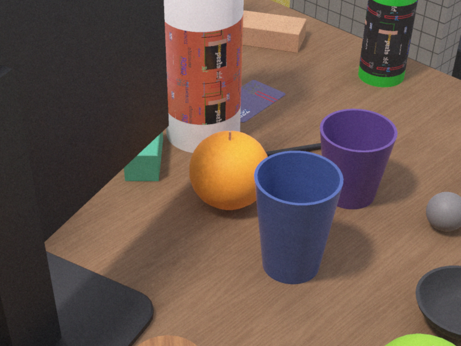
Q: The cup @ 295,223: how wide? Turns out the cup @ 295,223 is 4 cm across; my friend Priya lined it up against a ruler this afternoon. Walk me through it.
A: Real span = 4.0 cm (your figure)
There's nothing to calculate: the width is 4.0 cm.
